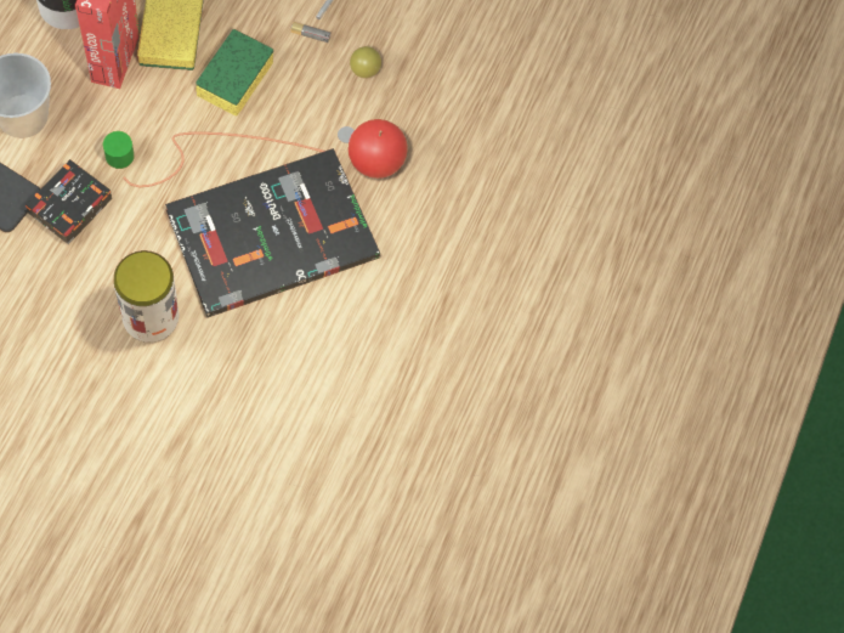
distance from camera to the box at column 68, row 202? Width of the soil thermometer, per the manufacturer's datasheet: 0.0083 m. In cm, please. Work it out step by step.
Actual span ≈ 8.4 cm
Opposite edges: (45, 227), (92, 176)
Apparent span = √((92 − 45)² + (227 − 176)²) = 69 px
Focal length ≈ 1370 px
Depth = focal length × actual span / apparent span = 1370 × 8.4 / 69 = 166.8 cm
